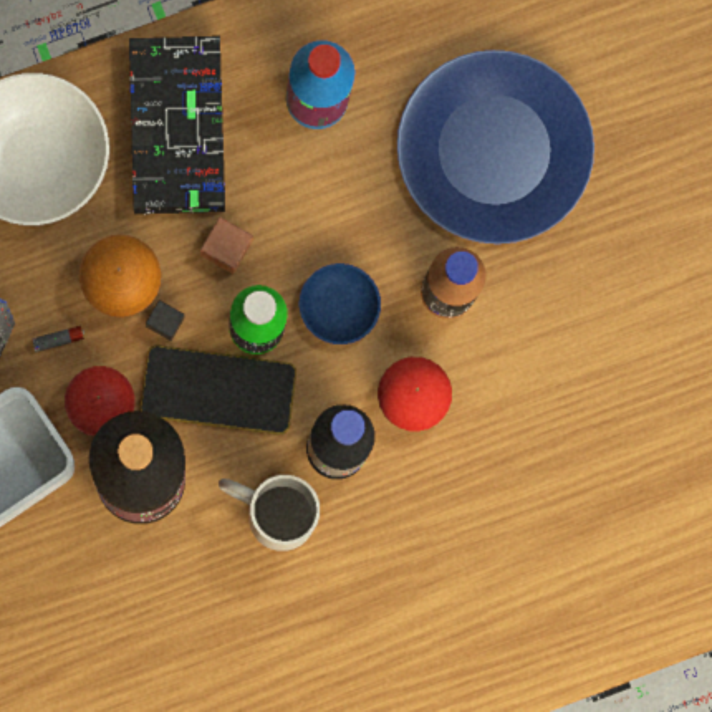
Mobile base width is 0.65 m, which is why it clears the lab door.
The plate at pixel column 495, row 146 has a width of 0.19 m.
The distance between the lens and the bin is 3.13 m.
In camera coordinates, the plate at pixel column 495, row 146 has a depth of 3.18 m.
